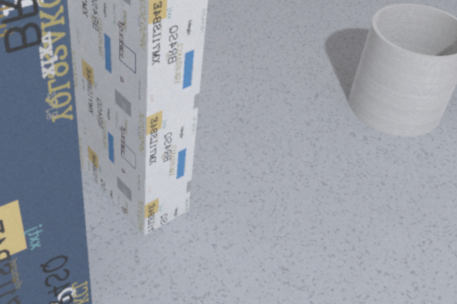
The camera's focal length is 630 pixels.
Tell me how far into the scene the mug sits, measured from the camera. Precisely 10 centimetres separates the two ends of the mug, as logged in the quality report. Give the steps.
Real span = 10.0 cm (given)
Edge pixels: (387, 133), (437, 8)
Span in pixels = sqrt((437 - 387)^2 + (133 - 8)^2) = 135 px
Depth = focal length * real span / span in pixels = 630 * 10.0 / 135 = 46.7 cm
